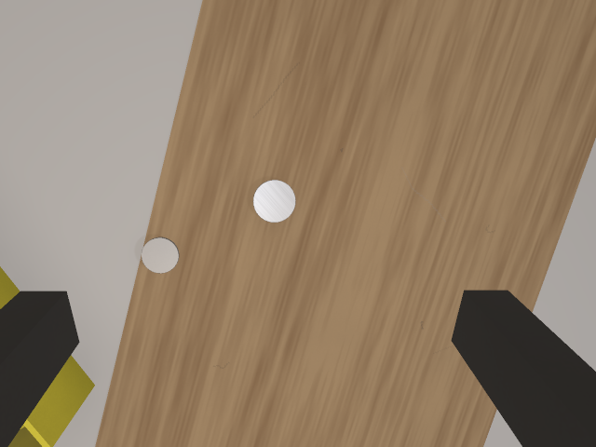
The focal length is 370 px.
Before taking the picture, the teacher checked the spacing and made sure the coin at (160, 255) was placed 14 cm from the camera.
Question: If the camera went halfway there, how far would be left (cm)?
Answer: 7

